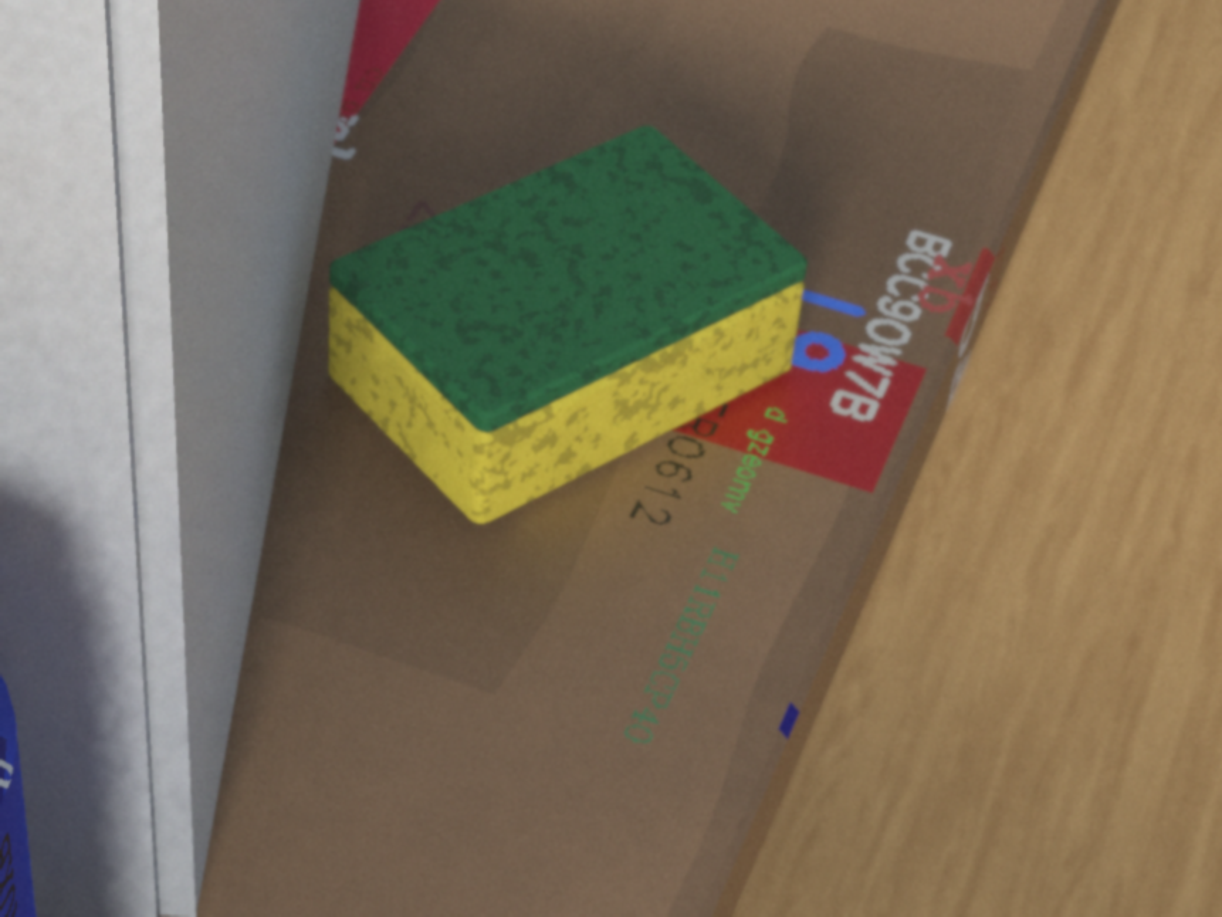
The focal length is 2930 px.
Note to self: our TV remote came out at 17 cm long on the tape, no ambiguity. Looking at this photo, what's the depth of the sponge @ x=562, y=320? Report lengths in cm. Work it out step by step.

Actual size: about 9.5 cm
Endpoints: (366, 413), (757, 217)
Size in pixels = sqrt((757 - 366)^2 + (413 - 217)^2) = 437 px
Depth = focal length * actual size / size in pixels = 2930 * 9.5 / 437 = 63.7 cm
